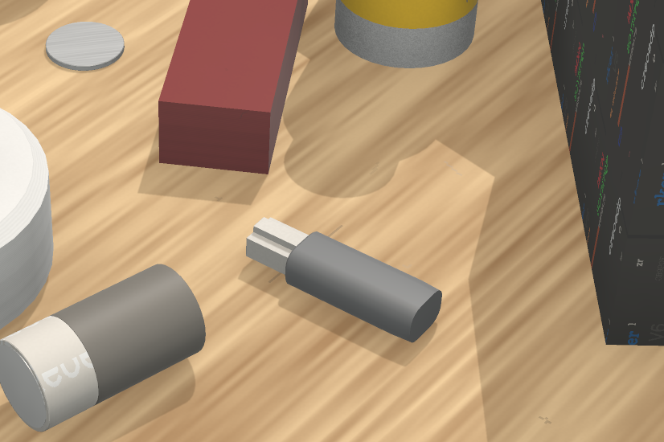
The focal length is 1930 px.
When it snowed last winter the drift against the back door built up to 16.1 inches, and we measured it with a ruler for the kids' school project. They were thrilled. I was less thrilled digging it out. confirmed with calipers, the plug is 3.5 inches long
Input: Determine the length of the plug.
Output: 3.5 inches
